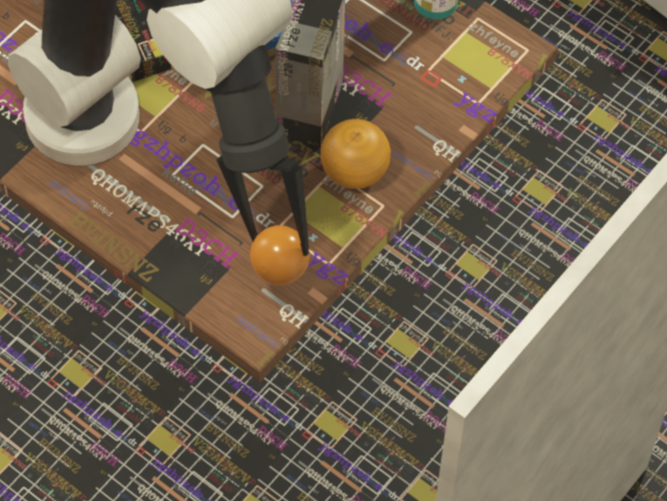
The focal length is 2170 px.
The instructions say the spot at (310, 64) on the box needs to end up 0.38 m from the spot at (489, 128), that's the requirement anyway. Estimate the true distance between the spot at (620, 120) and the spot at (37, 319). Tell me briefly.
About 1.06 m.
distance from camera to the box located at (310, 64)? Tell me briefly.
Estimated at 2.51 m.
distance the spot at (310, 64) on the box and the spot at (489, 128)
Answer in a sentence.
I get 0.29 m.
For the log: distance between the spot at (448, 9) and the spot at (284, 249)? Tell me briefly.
Close to 0.47 m.
